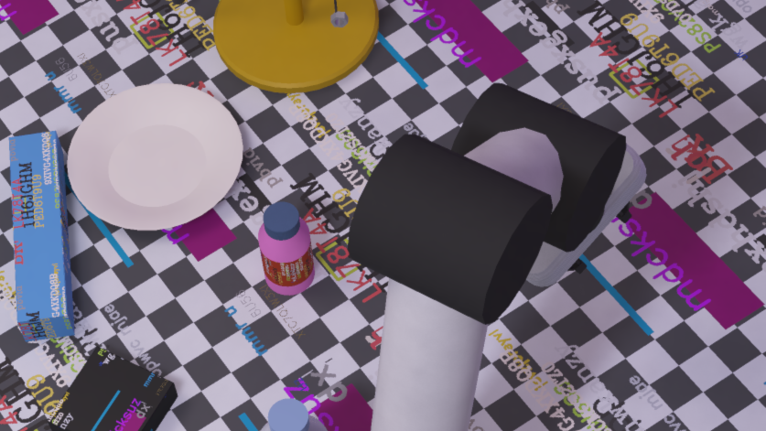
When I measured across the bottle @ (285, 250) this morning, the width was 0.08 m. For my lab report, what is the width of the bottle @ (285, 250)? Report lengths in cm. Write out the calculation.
True span ≈ 8.0 cm (as stated)
There's nothing to calculate: the width is 8.0 cm.
